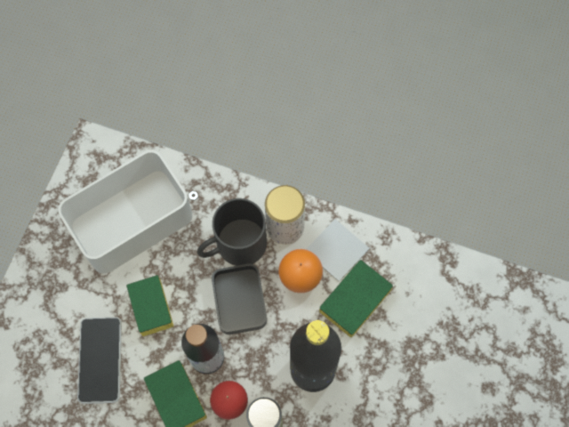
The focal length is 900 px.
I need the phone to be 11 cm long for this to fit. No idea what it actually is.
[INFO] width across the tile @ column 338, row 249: 8 cm.
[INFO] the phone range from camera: 149 cm.
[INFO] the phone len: 14 cm.
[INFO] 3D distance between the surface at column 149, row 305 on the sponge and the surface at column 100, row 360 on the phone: 12 cm.
